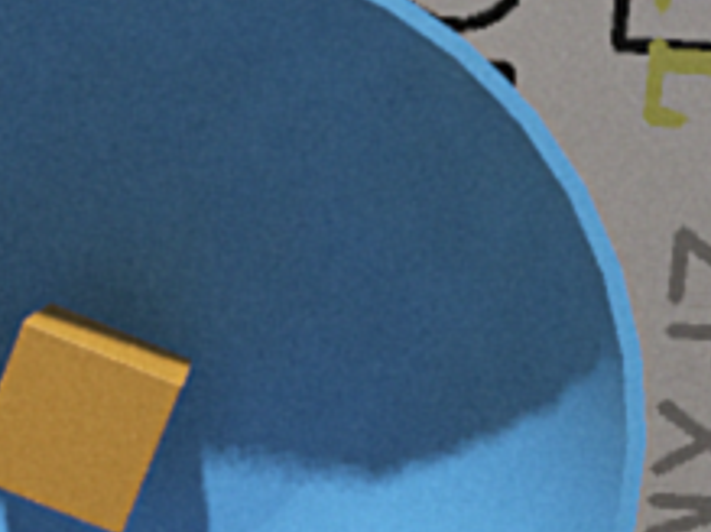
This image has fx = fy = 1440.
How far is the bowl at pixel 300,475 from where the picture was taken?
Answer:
28.3 cm.
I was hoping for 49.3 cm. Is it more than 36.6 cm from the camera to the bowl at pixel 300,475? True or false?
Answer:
false
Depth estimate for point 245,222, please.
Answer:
Roughly 27.7 cm.
